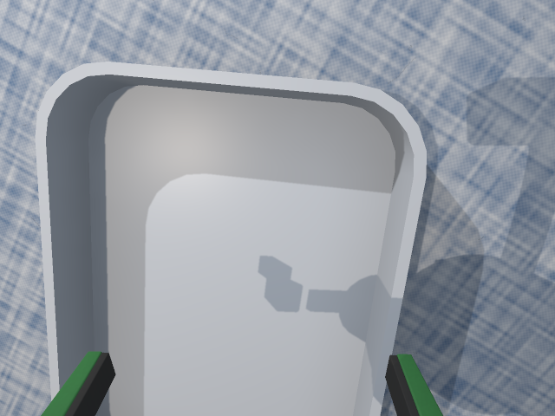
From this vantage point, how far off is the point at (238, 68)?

180 mm

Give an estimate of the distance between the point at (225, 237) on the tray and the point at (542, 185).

177 mm

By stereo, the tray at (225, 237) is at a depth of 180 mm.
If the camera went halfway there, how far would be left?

90 mm

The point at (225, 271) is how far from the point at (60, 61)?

139 mm

